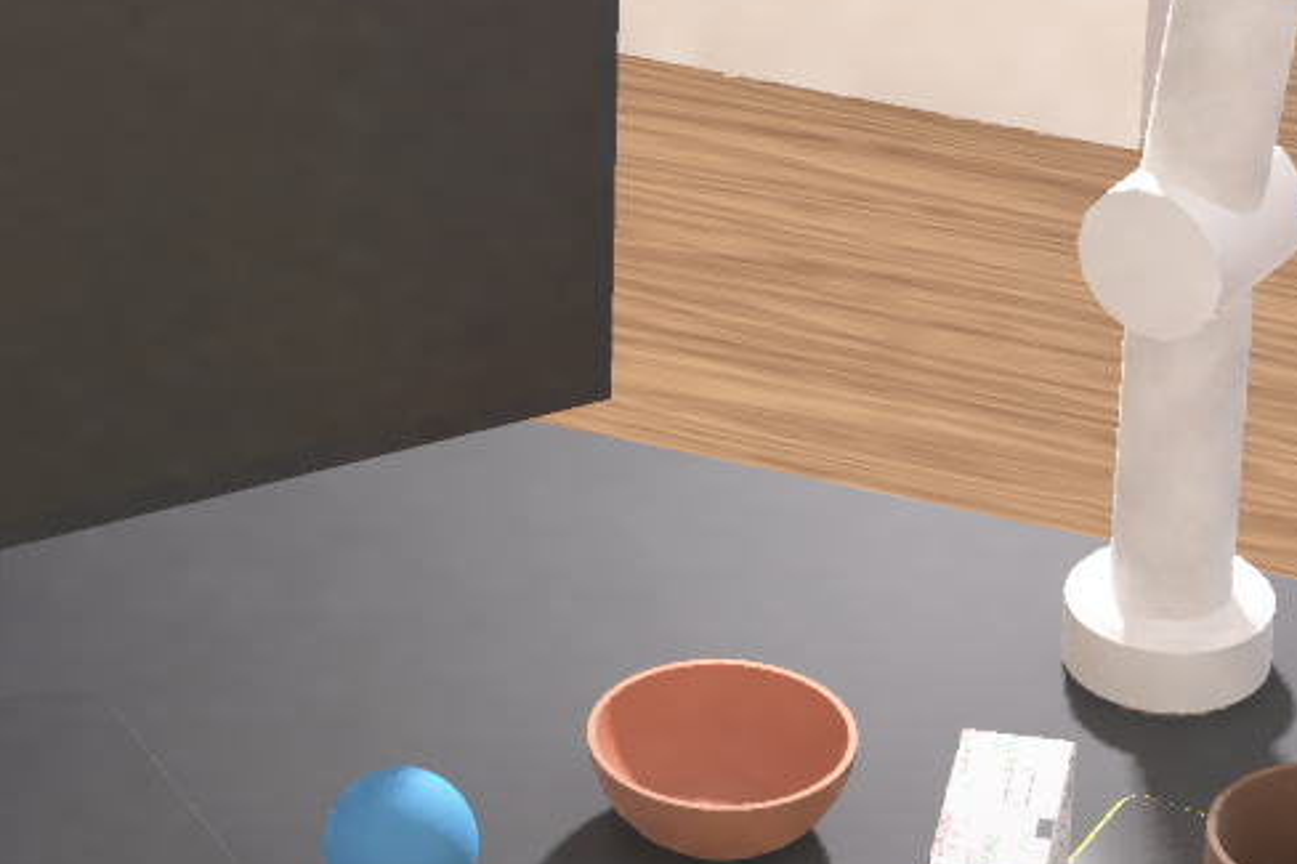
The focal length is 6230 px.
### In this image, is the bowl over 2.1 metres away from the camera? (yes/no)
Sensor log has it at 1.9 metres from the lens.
No.

